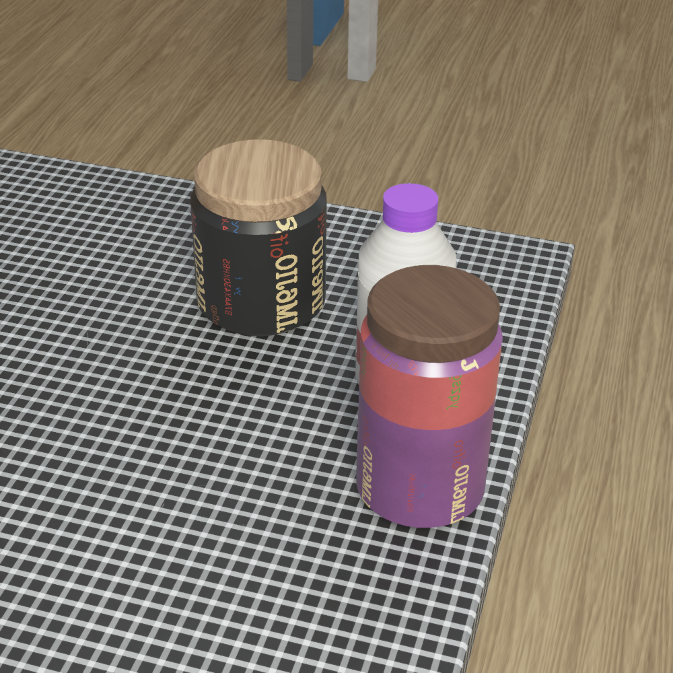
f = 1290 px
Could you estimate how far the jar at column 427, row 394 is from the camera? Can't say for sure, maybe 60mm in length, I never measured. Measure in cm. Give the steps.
True span ~ 13.7 cm
Endpoints: (424, 527), (434, 265)
Apparent span = sqrt((434 - 424)**2 + (527 - 265)**2) = 262 px
Distance from the camera = focal length * true span / apparent span = 1290 * 13.7 / 262 = 67.5 cm
